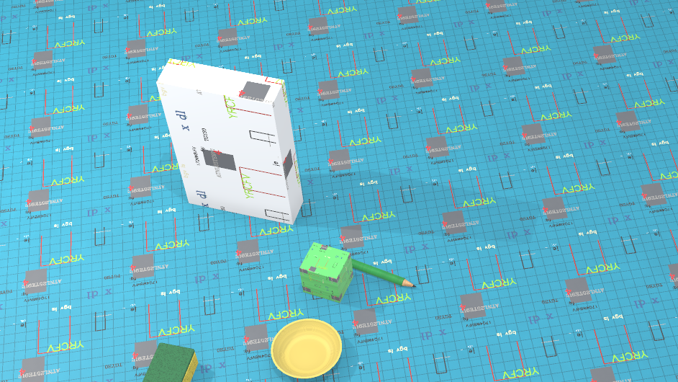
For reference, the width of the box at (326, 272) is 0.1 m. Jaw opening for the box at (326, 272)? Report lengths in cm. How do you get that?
Physical span ≈ 10.0 cm (your figure)
No estimate is needed, so the answer is 10.0 cm.
